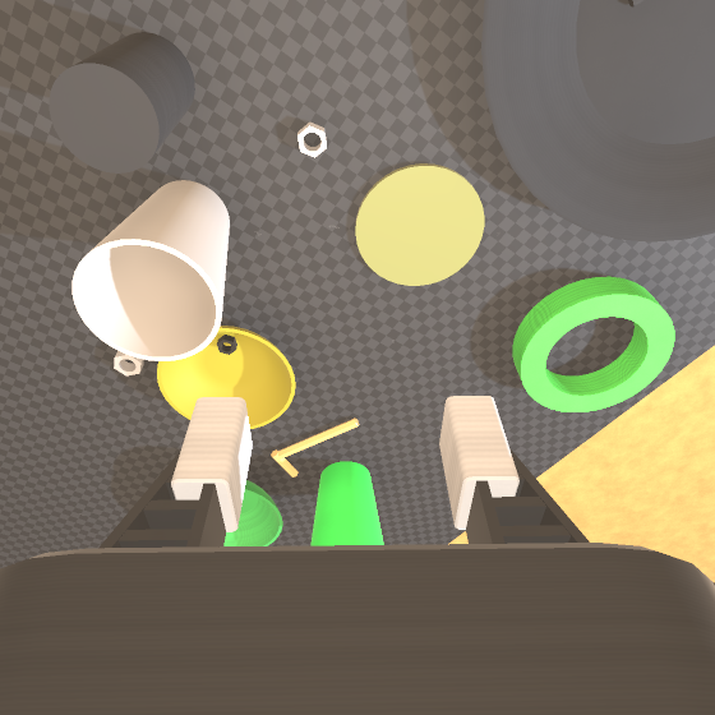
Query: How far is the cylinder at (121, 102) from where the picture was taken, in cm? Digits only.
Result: 23.7
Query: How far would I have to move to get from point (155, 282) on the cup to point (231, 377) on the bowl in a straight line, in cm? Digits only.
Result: 12.1
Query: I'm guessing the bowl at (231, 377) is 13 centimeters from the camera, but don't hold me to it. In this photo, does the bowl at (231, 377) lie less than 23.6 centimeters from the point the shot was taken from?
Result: No.
